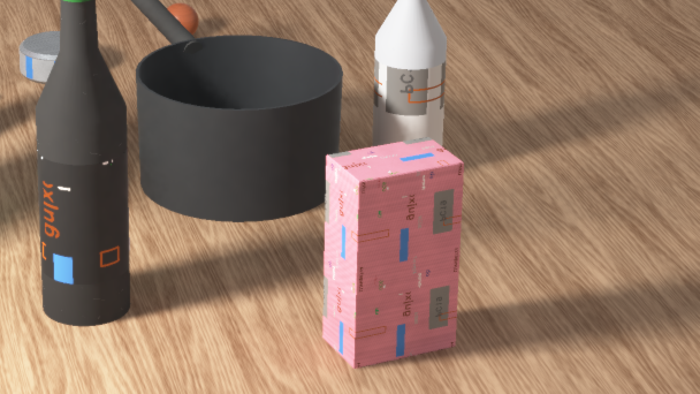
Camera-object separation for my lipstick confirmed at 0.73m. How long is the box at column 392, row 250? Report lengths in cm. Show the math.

Depth: about 171.9 cm
Endpoints: (390, 359), (395, 143)
Apparent size = sqrt((395 - 390)^2 + (359 - 143)^2) = 216 px
Focal length: about 2100 px
Physical size = depth * apparent size / focal length = 171.9 * 216 / 2100 = 17.7 cm
